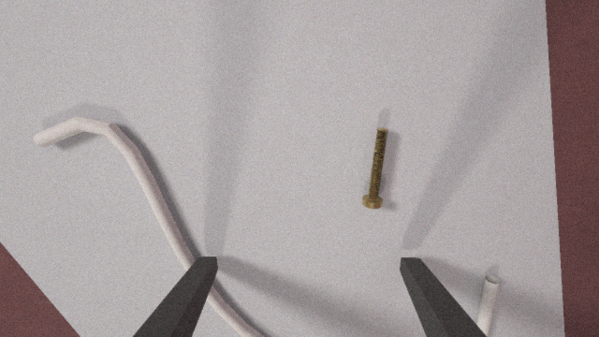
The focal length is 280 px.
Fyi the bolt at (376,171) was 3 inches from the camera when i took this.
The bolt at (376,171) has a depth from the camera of 3 inches.
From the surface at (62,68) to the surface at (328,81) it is 2.6 inches.
